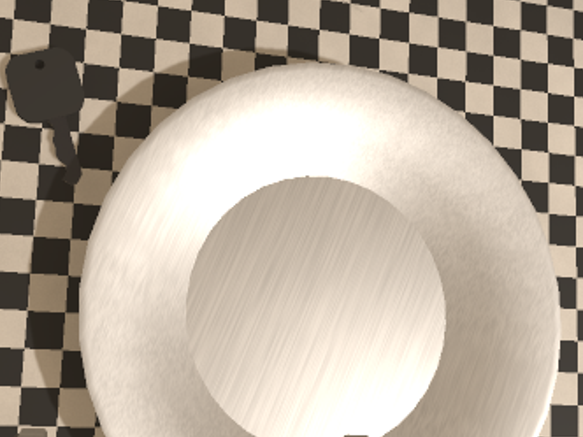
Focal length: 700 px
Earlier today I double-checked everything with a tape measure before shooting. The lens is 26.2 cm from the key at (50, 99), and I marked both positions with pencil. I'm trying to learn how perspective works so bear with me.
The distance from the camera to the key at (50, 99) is 26.2 cm.
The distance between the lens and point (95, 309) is 24.2 cm.
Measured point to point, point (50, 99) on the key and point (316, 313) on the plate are 13.6 cm apart.
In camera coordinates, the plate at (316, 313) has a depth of 28.8 cm.
